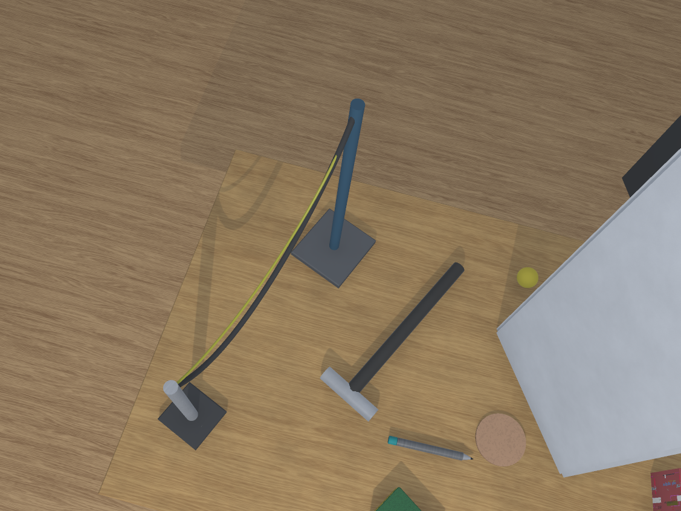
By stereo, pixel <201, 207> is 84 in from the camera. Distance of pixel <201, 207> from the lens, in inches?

84 in

